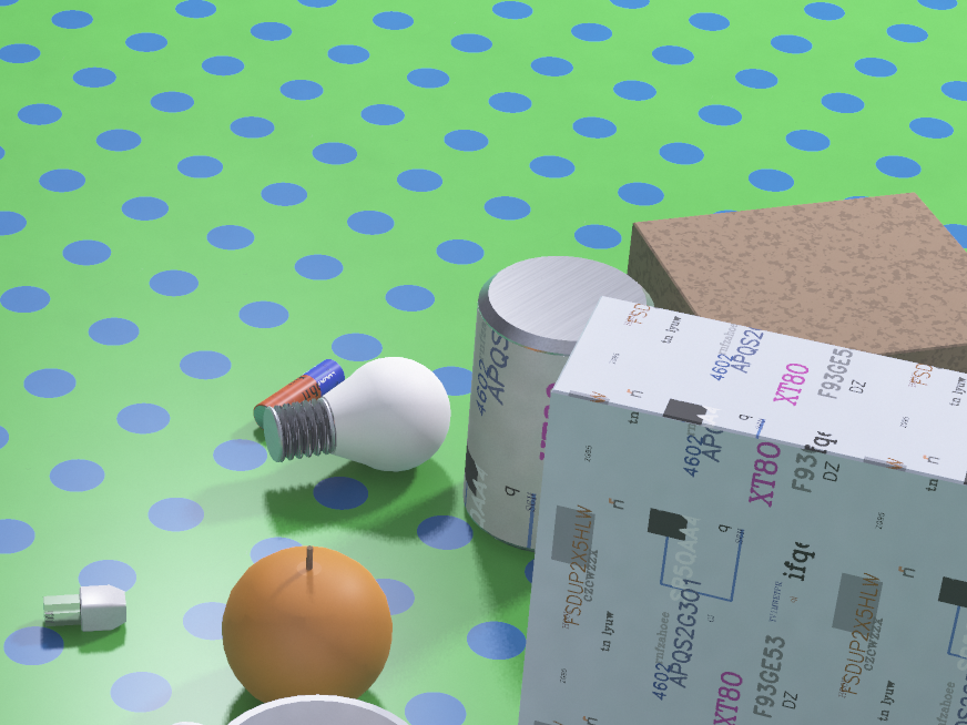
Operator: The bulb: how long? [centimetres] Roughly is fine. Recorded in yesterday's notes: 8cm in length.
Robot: I'll go with the given 8cm.
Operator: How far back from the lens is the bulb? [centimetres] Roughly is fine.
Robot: The depth is 109cm.
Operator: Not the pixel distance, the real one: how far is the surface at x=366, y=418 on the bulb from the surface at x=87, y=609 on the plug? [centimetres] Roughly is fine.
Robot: I get 15cm.
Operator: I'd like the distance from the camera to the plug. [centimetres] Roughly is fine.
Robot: 102cm from the camera.
